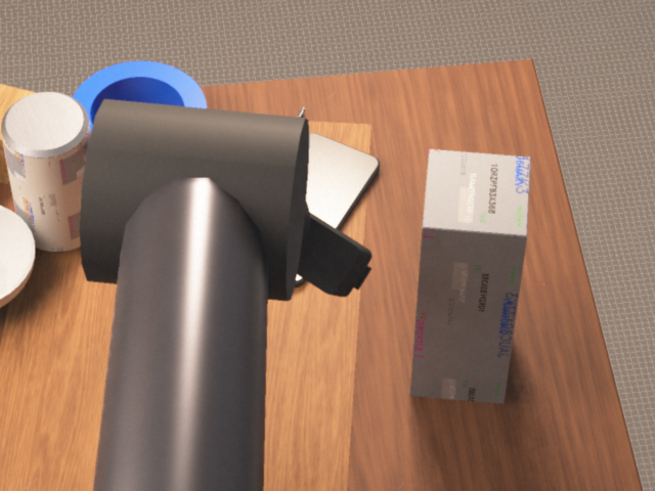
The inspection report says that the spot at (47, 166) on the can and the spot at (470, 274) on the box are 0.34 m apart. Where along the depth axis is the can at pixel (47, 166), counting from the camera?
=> 1.49 m
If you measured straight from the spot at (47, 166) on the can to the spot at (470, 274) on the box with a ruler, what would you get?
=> 0.34 m
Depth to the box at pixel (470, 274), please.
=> 1.37 m
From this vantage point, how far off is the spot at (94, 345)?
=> 1.52 m
